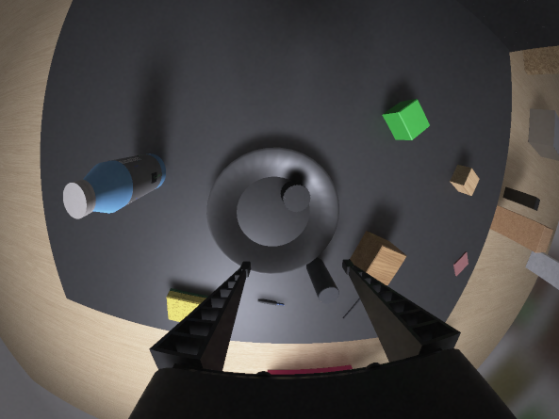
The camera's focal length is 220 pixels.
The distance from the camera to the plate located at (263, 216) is 304 mm.
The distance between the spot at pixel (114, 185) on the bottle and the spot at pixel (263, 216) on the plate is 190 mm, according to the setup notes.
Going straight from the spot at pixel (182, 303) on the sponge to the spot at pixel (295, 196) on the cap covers 240 mm.
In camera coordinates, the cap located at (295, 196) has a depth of 265 mm.
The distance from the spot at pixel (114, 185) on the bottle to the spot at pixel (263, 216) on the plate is 190 mm.
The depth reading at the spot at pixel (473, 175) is 285 mm.
